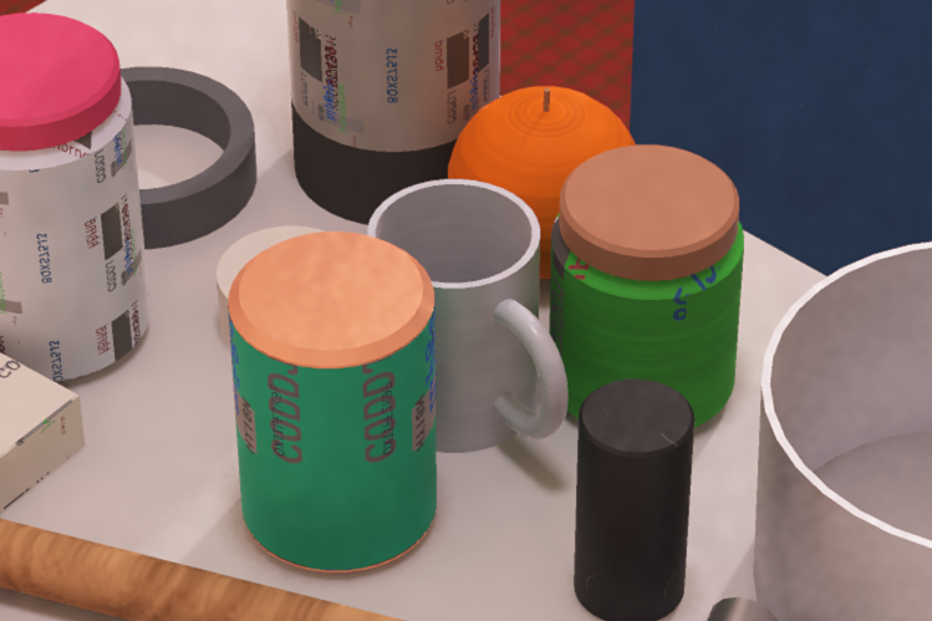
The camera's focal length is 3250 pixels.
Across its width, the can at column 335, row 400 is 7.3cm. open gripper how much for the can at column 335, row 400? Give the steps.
Actual size ≈ 7.3 cm (given)
Answer: 7.3 cm
